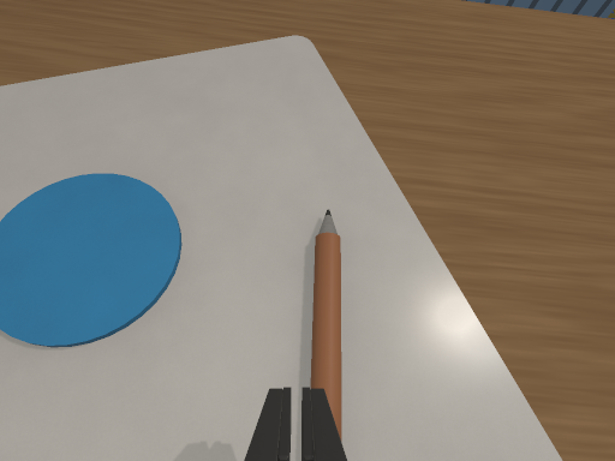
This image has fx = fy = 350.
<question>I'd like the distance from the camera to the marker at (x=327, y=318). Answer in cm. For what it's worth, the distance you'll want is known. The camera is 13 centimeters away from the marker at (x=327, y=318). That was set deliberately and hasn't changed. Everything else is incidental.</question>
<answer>13 centimeters</answer>
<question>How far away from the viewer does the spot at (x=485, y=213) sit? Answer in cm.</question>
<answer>~17.1 centimeters</answer>
